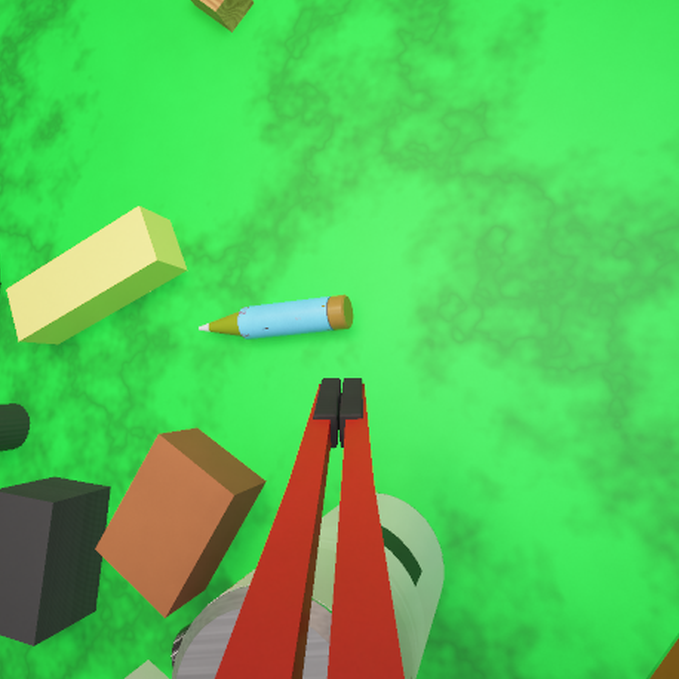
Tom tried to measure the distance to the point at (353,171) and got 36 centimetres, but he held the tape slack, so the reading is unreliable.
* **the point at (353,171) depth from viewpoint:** 27 centimetres.
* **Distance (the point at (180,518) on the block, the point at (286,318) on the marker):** 12 centimetres.
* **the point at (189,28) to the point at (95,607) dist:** 38 centimetres.
